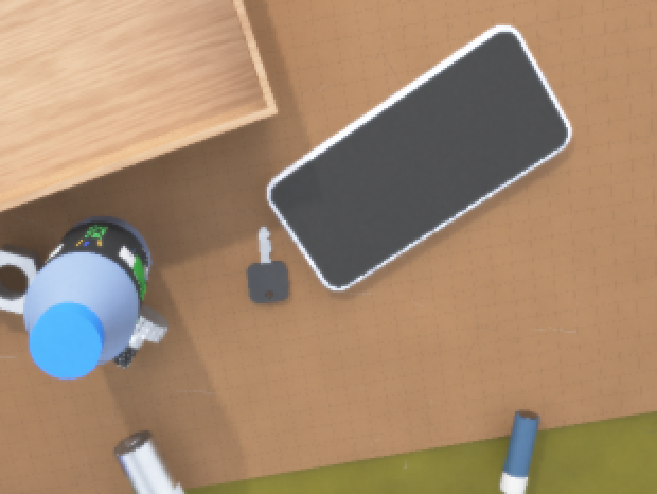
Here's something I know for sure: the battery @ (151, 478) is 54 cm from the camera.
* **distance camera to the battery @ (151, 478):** 54 cm.
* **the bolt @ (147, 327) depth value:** 52 cm.
